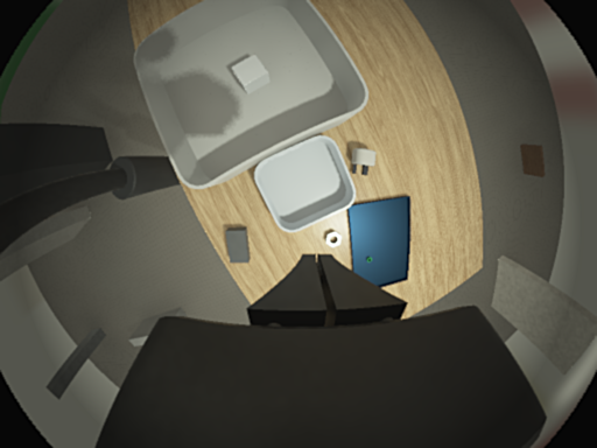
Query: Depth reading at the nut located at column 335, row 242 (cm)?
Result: About 37.6 cm
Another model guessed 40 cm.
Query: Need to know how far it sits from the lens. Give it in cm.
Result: About 37.6 cm
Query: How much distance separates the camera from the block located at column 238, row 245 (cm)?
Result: About 35.1 cm
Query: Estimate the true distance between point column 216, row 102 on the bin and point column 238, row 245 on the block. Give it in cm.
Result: About 25.8 cm
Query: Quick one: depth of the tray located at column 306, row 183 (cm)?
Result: About 34.8 cm
